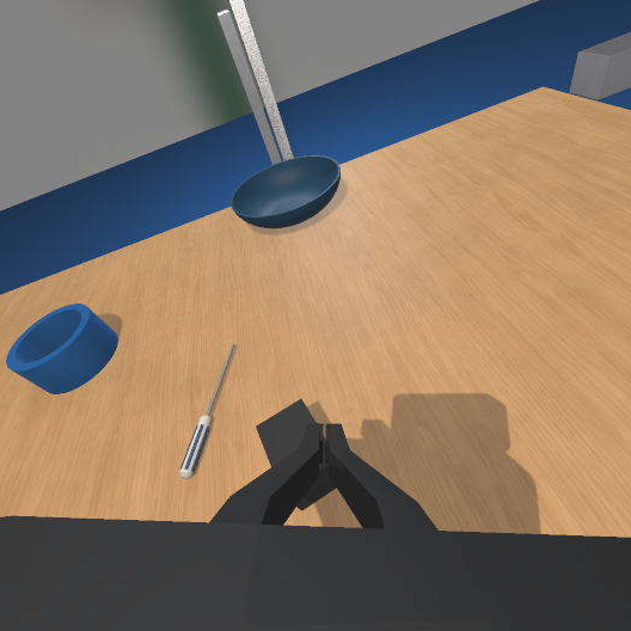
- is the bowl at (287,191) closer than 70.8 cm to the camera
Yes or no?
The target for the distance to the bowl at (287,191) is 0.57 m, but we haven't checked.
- yes
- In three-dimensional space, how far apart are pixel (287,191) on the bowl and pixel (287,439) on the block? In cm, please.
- 42.9 cm
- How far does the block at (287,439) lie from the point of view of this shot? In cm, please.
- 22.8 cm.
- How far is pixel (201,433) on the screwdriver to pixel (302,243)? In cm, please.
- About 26.9 cm apart.
